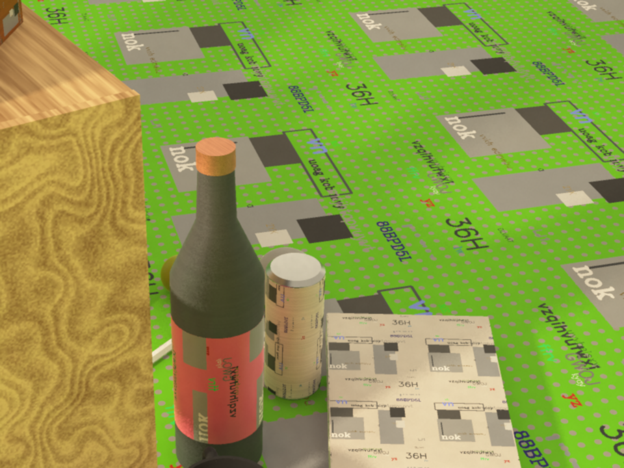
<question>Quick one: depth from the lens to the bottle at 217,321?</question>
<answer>around 95.6 cm</answer>
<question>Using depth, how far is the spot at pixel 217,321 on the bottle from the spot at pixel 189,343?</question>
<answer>around 3.6 cm</answer>
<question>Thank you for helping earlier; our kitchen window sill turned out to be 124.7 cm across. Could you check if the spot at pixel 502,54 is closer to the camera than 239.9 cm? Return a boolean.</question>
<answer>true</answer>
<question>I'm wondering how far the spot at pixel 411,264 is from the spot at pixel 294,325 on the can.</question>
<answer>around 28.4 cm</answer>
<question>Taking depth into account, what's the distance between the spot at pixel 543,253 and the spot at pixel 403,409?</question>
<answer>around 35.5 cm</answer>
